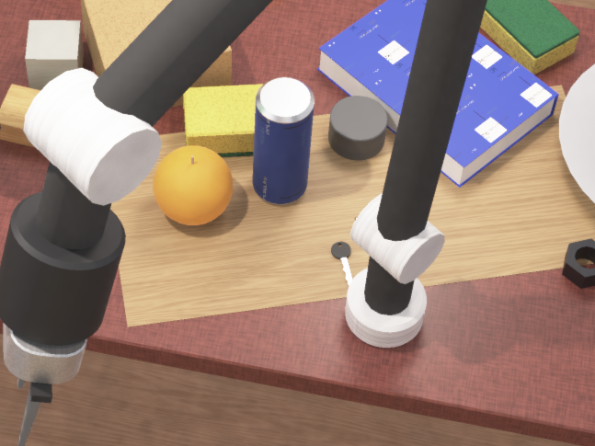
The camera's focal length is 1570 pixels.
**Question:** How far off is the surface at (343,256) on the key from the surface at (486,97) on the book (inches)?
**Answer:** 9

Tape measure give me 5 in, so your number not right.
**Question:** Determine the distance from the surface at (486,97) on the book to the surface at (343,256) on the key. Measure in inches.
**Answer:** 5

